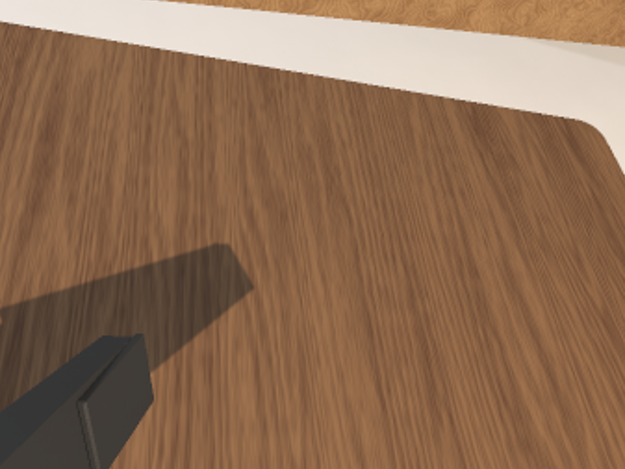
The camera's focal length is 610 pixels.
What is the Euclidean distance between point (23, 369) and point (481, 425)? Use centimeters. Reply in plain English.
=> Roughly 17.2 centimeters in a straight line.
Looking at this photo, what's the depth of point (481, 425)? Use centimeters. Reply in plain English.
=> 24.2 centimeters from the camera.
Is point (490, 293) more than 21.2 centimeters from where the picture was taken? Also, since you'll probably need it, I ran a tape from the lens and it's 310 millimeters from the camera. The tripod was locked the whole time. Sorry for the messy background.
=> Yes.
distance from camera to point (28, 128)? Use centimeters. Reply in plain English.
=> That's 31.3 centimeters.
